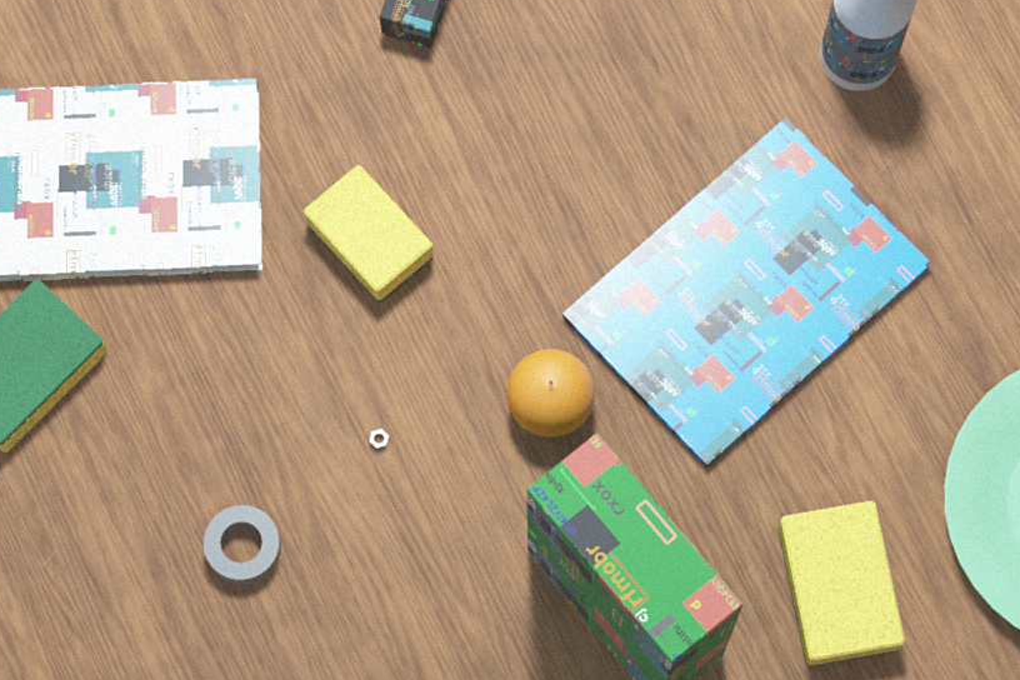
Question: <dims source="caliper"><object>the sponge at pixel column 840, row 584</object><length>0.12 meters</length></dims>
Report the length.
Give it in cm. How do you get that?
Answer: Real size = 12.0 cm, as given
Answer: 12.0 cm
